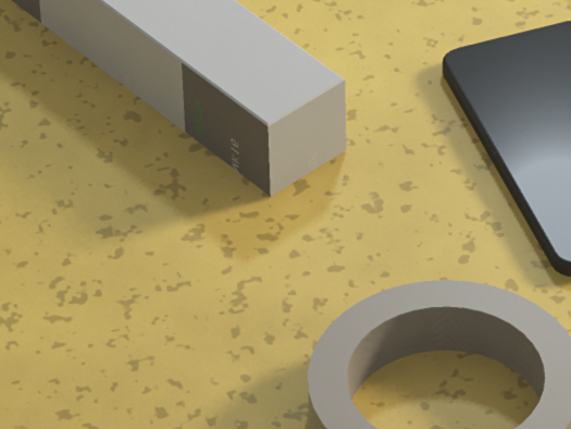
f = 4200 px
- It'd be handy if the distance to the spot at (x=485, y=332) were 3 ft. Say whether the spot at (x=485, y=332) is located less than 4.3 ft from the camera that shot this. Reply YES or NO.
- NO
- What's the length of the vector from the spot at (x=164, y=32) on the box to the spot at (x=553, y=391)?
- 0.8 ft
